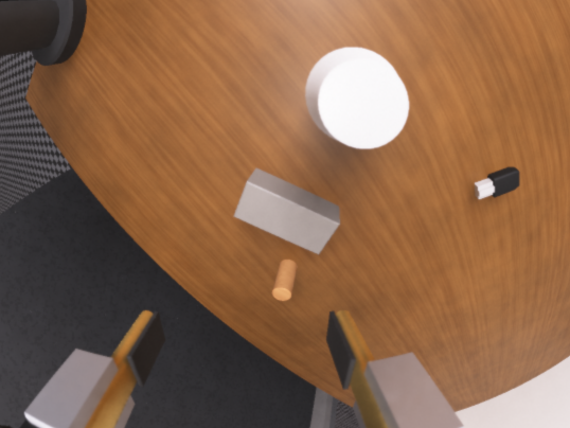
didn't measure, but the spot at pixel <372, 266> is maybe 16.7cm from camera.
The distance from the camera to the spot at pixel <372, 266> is 22.5cm.
